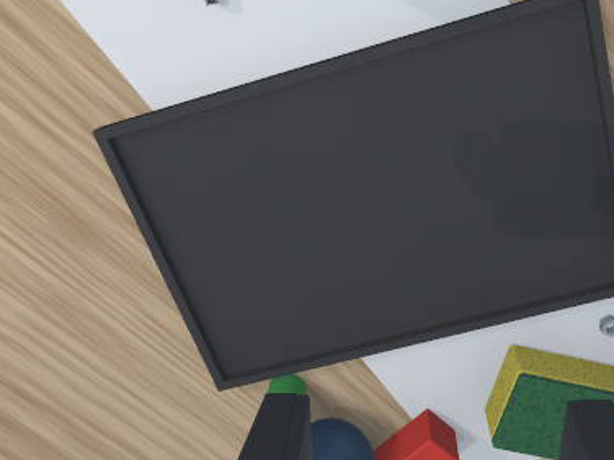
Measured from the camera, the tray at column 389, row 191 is 38.1cm away.
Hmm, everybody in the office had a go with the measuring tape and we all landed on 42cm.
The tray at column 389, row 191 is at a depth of 42cm.
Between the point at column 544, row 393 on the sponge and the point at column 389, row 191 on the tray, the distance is 19.2cm.
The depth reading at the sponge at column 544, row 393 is 43.6cm.
